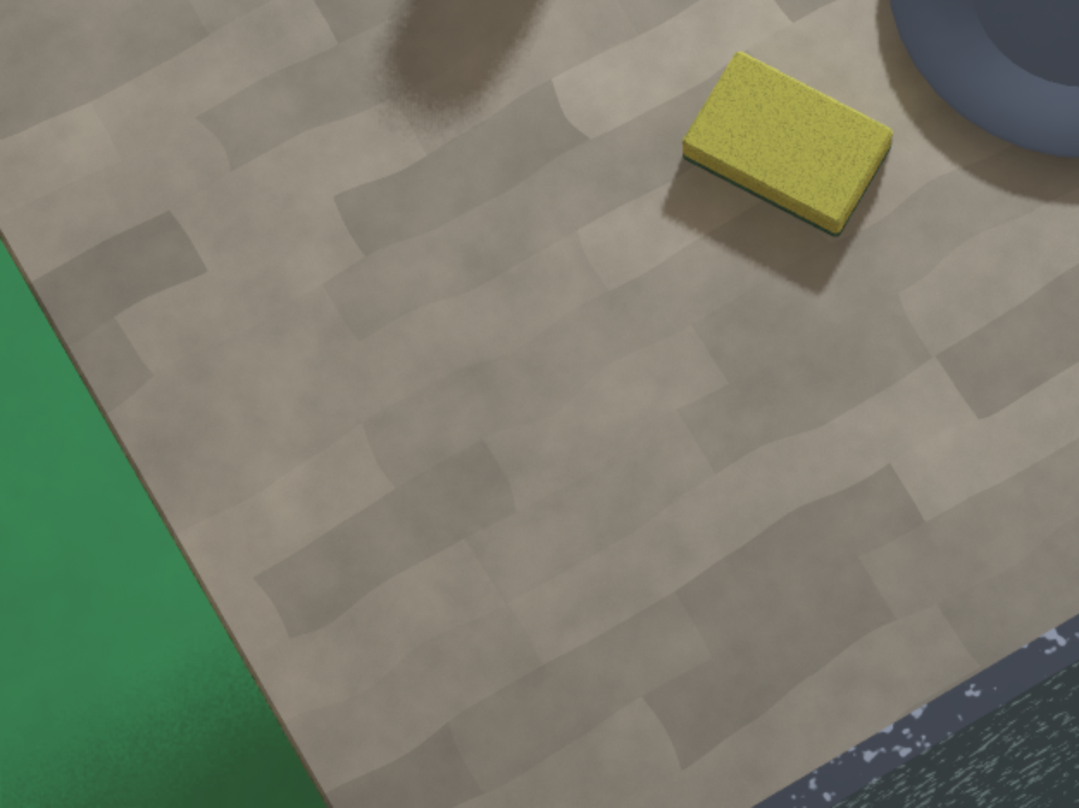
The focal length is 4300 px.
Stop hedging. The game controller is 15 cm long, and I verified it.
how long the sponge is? Maybe 11 cm.
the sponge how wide It's about 7 cm across.
